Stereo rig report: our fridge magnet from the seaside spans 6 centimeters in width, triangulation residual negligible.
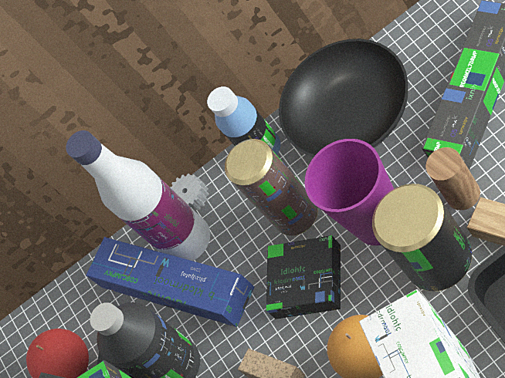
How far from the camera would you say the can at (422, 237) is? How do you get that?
Physical size ≈ 7.1 cm
Edges: (392, 258), (452, 217)
Size in pixels = √((452 − 392)² + (258 − 217)²) = 73 px
Focal length ≈ 1370 px
Distance = focal length × physical size / size in pixels = 1370 × 7.1 / 73 = 133.2 cm
